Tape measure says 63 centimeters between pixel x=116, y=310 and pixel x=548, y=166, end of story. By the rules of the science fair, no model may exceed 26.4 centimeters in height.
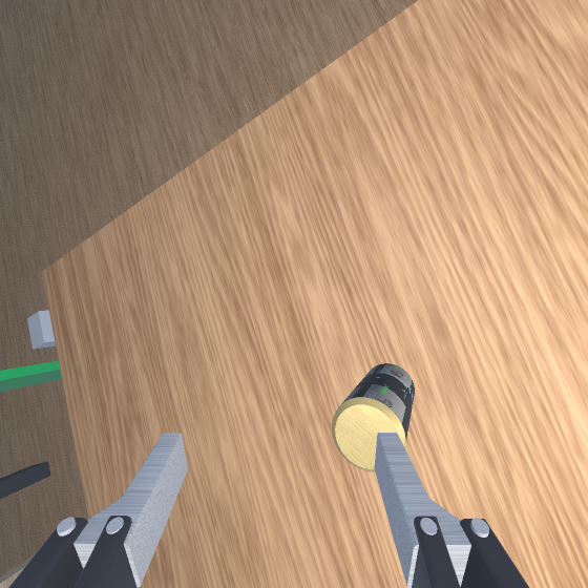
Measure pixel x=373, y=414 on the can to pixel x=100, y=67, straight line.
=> 284 centimeters
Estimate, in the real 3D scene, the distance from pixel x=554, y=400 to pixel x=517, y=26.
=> 36.1 centimeters
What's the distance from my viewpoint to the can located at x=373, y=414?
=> 21.1 centimeters
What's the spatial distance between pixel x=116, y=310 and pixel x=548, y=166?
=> 63 centimeters
